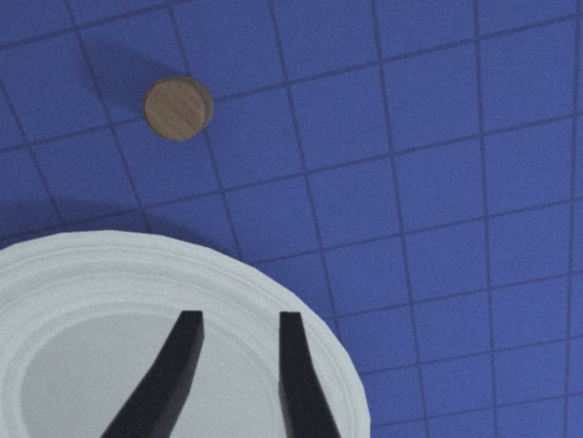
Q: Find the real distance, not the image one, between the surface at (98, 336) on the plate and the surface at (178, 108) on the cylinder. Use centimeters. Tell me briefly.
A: Around 14.2 cm.
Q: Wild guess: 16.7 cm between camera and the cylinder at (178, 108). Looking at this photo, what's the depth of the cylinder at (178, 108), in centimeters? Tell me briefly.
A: I'd estimate 16.2 cm.
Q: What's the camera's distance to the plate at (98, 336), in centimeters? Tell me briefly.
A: Roughly 22.5 cm from the viewpoint.
